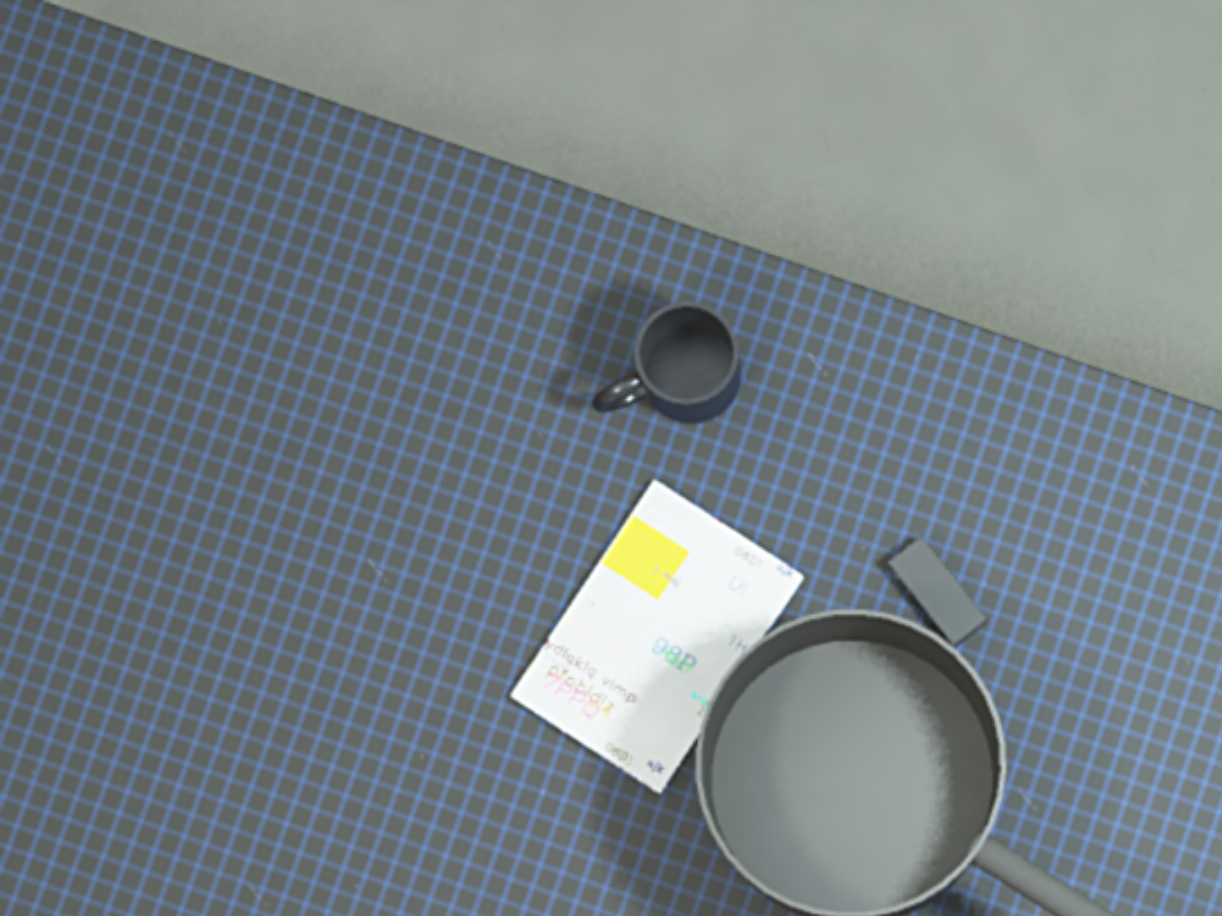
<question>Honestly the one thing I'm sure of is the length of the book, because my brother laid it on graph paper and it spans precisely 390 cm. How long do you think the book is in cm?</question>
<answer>That 390 cm doesn't fit this picture. I'd estimate 17 cm.</answer>
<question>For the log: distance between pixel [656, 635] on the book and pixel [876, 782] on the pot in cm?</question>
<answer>18 cm</answer>
